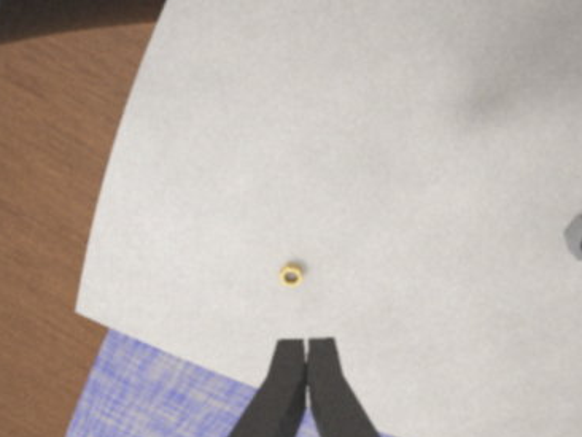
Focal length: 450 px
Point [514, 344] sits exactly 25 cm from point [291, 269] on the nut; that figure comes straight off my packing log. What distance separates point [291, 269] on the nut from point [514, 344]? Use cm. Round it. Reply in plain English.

Measured in 3D, the distance from point [291, 269] on the nut to point [514, 344] is 25 cm.

